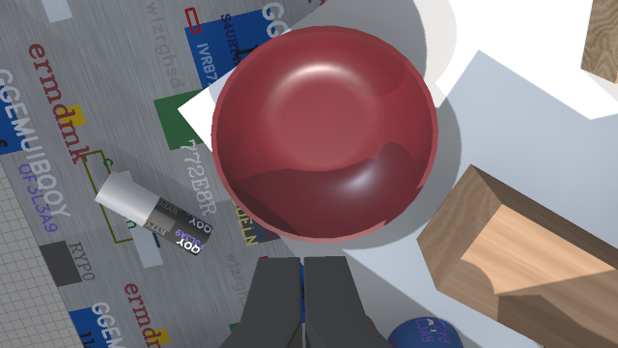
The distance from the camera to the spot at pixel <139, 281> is 39.5 cm.
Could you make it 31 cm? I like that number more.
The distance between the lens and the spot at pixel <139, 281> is 39.5 cm.
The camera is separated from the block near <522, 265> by 32.4 cm.
